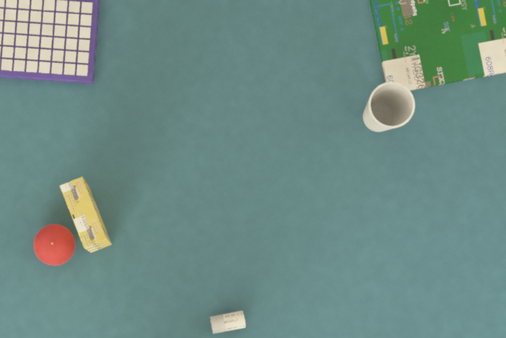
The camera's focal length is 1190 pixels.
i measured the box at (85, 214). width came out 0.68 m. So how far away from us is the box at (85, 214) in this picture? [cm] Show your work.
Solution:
0.68 m can't be right, so I'll go by the picture.
Physical size ≈ 3.6 cm
Edge pixels: (73, 219), (98, 210)
Size in the image = √((98 - 73)² + (219 - 210)²) = 27 px
Distance = focal length · physical size / size in the image = 1190 · 3.6 / 27 = 158.7 cm
